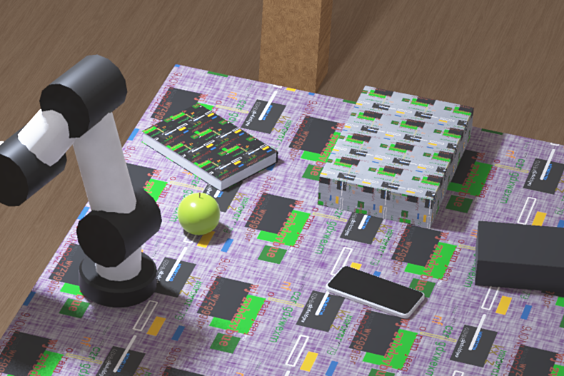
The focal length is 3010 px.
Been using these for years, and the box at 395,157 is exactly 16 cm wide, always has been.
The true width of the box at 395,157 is 16 cm.
